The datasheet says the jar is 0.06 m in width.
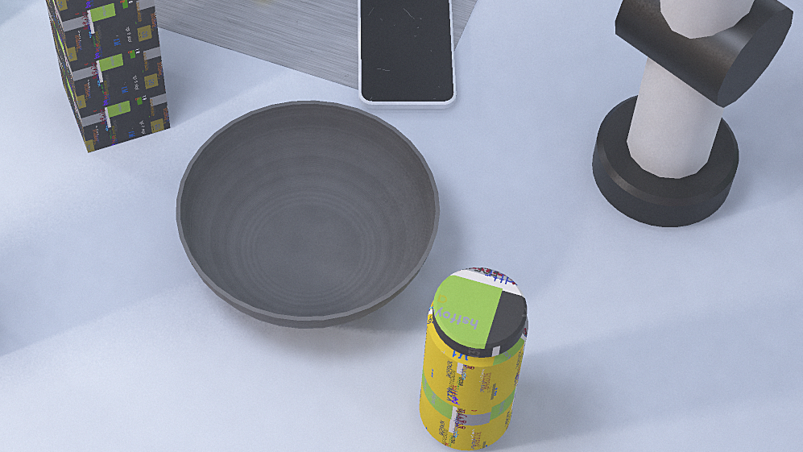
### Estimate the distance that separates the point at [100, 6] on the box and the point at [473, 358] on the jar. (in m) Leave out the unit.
0.354

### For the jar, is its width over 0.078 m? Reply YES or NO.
NO

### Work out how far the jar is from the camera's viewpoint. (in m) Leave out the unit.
1.033

